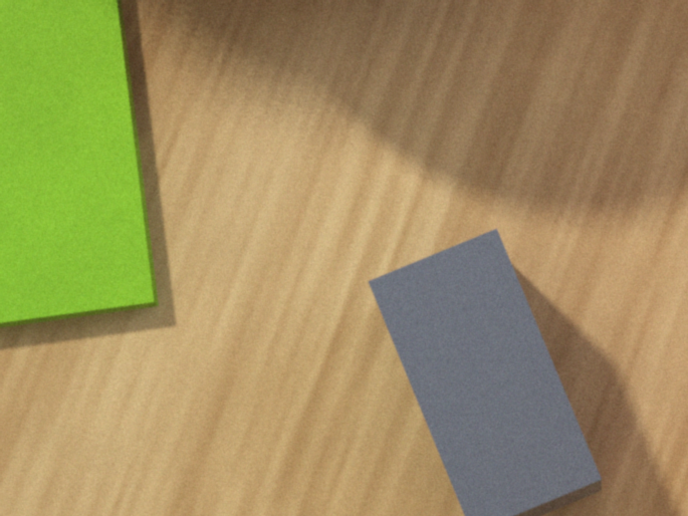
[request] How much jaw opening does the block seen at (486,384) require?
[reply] Roughly 0.8 in.
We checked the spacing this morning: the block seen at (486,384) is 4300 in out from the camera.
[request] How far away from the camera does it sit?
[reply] I think there's been a mix-up: it looks like 14.2 in, not 4300 in.
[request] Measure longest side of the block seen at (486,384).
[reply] Roughly 1.7 in.
